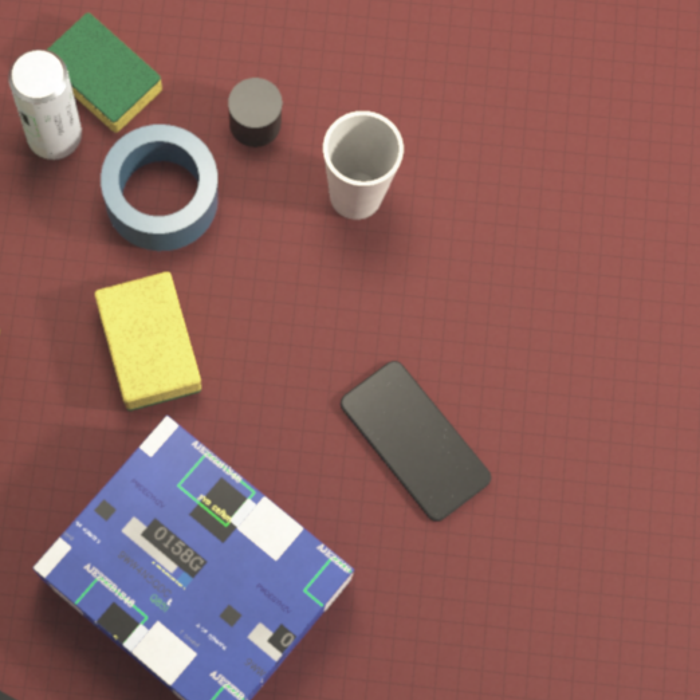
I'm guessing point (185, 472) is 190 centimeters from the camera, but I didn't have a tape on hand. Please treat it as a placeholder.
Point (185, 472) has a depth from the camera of 147 centimeters.
